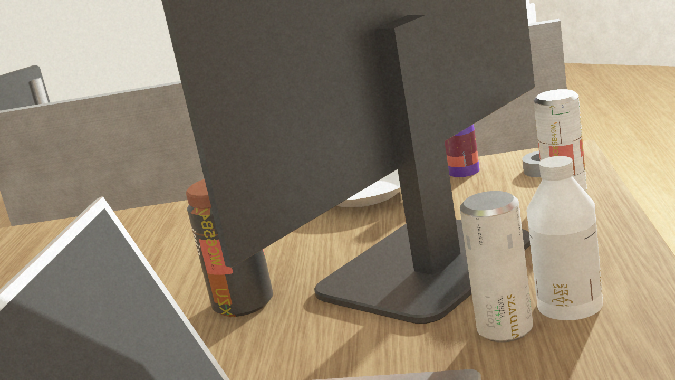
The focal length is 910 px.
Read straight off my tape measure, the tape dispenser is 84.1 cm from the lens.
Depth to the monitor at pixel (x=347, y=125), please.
89.2 cm
